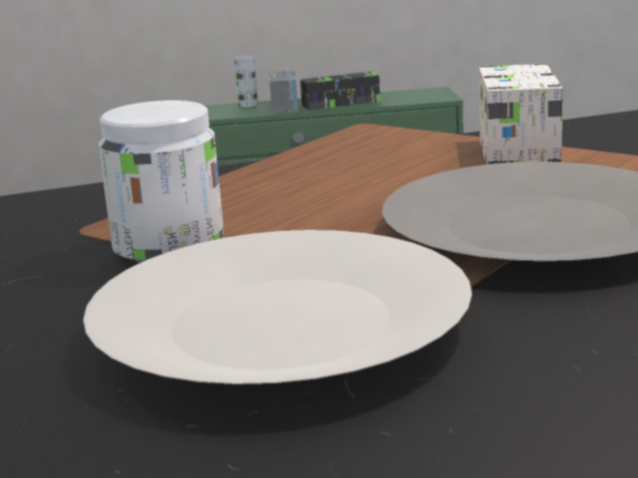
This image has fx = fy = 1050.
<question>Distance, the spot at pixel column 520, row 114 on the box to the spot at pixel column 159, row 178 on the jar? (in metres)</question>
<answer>approximately 0.348 meters</answer>
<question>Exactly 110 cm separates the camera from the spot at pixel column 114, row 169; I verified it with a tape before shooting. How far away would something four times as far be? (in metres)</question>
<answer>4.4 meters</answer>
